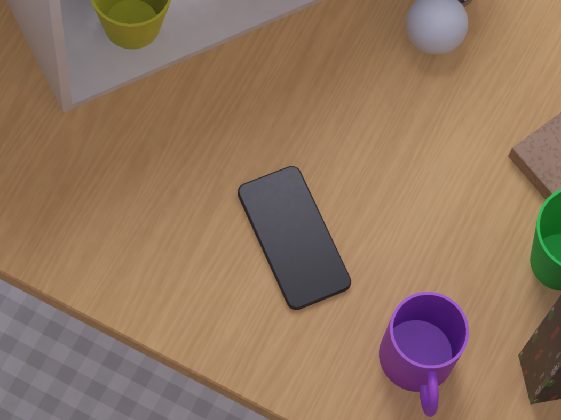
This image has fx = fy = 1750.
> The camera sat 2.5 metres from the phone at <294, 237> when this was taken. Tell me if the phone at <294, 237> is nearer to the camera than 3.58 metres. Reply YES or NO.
YES.
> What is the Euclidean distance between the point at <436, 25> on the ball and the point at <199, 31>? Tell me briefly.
0.35 metres
